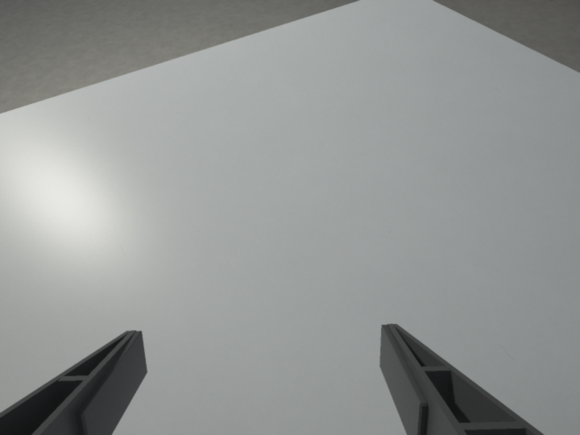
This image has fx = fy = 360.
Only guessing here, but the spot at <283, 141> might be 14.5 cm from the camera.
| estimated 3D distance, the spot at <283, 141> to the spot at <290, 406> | 26.9 cm |
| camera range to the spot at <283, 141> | 40.4 cm |
